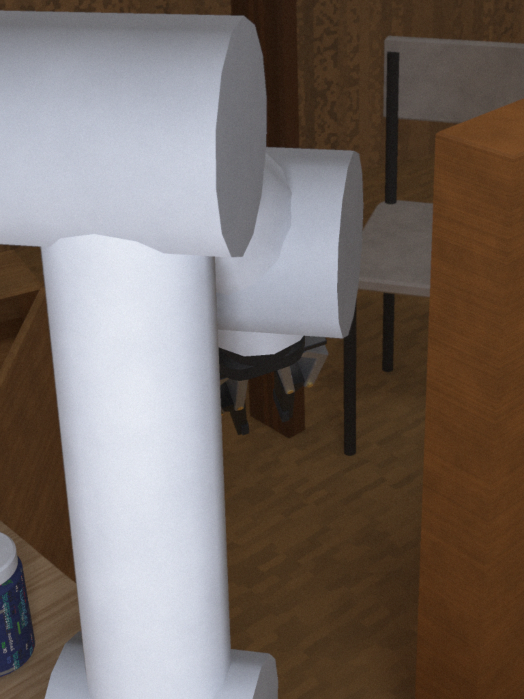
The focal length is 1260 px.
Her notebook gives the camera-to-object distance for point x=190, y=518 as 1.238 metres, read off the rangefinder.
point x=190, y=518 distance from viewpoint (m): 1.238
